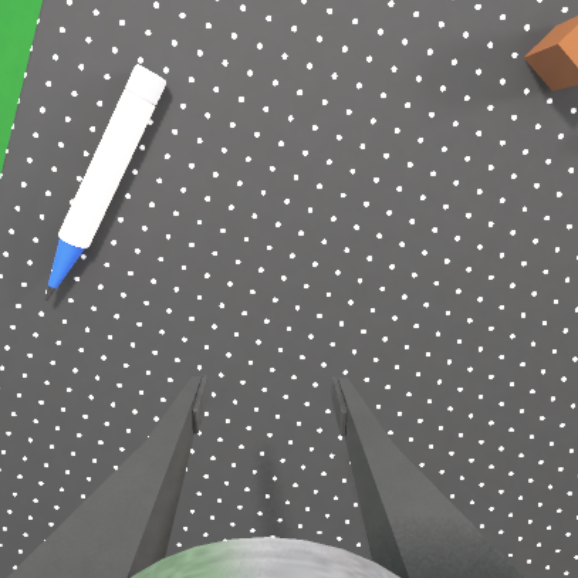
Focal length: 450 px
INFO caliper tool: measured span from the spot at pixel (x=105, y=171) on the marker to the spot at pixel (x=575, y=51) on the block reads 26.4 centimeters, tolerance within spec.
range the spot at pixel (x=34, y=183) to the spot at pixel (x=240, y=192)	13 centimeters.
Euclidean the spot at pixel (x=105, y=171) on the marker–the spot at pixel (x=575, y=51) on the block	26.4 centimeters.
